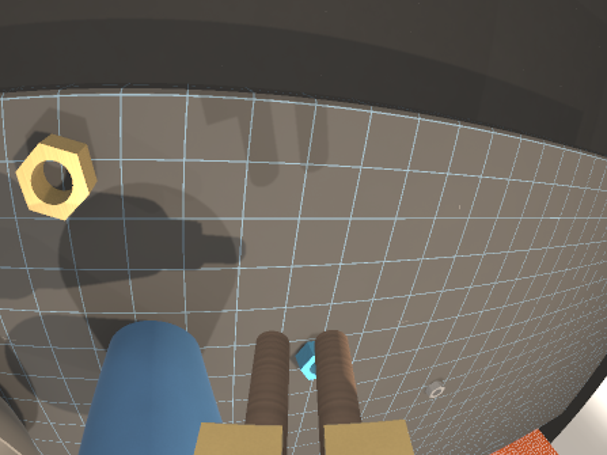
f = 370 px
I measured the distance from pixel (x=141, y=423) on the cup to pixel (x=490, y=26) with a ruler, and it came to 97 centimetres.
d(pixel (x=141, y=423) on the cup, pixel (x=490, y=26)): 97 centimetres
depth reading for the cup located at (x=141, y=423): 11.5 centimetres
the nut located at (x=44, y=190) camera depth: 12.5 centimetres
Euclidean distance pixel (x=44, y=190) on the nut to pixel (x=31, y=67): 60.8 centimetres
